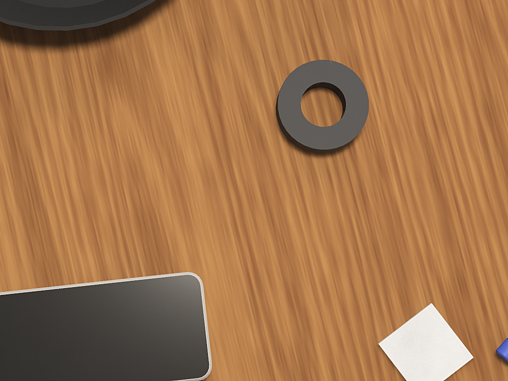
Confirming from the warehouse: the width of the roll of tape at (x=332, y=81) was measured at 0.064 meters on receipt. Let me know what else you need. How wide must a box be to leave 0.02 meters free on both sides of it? 0.104 meters
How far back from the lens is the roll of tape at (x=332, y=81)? 0.91 meters
